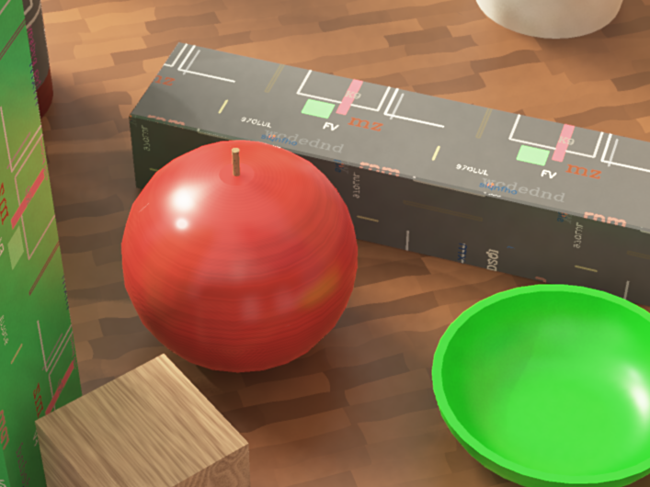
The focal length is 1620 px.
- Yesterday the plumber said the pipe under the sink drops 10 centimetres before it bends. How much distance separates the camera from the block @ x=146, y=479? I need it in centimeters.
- 47.6 cm
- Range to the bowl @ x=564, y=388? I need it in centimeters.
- 55.9 cm
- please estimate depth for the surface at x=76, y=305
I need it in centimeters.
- 59.3 cm
